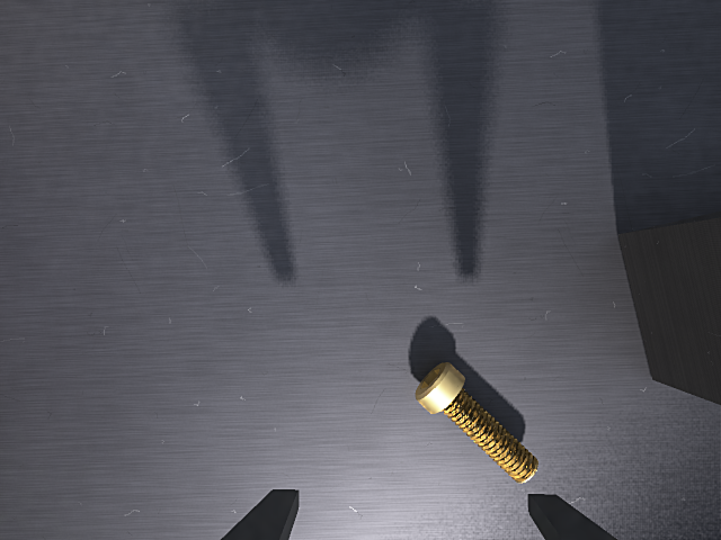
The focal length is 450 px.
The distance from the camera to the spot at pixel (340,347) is 0.18 m.
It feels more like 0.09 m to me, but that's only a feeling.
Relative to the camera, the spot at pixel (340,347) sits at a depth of 0.18 m.
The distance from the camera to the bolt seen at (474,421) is 0.165 m.
